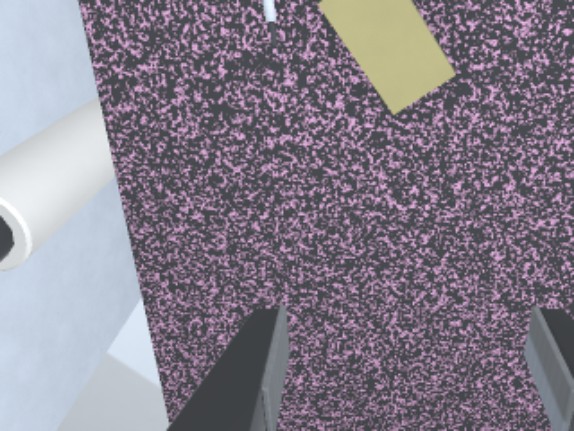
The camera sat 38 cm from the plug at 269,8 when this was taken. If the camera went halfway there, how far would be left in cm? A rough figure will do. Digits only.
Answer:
19
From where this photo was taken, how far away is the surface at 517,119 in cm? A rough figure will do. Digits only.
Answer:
39
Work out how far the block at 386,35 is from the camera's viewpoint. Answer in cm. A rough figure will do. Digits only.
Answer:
35
